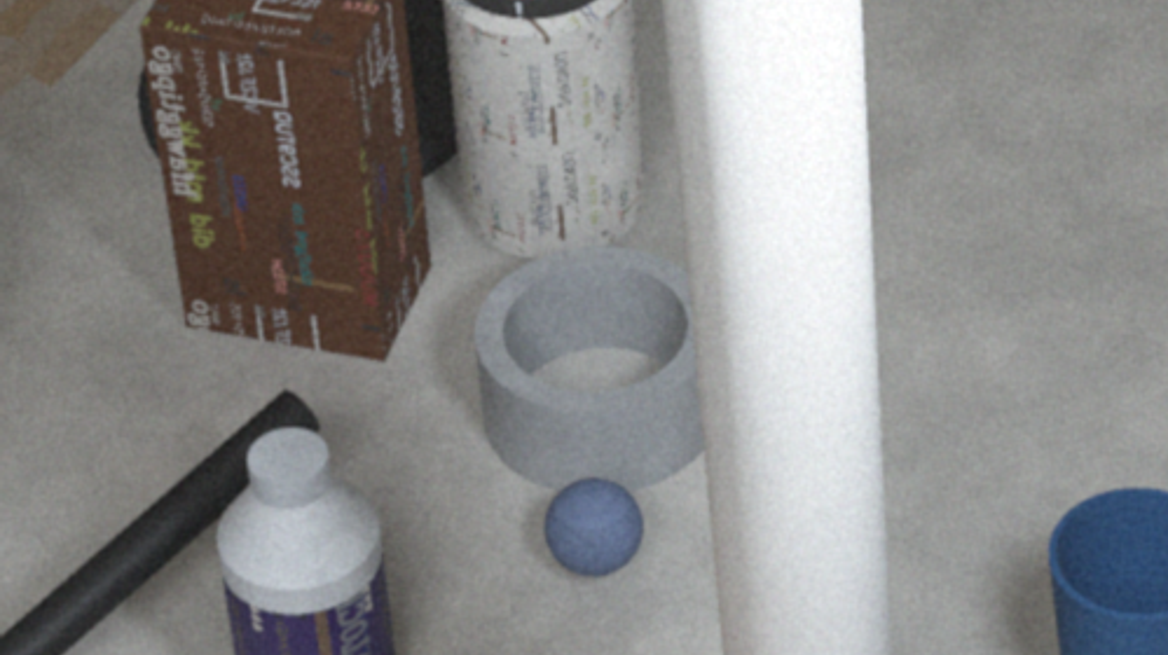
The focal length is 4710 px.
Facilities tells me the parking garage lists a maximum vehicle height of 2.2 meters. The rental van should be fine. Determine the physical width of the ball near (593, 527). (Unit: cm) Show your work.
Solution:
Distance from the camera ≈ 187.4 cm
Opposite edges: (544, 527), (642, 527)
Size in the image = 642 - 544 = 98 px
True size = distance from the camera × size in the image / focal length = 187.4 × 98 / 4710 = 3.9 cm
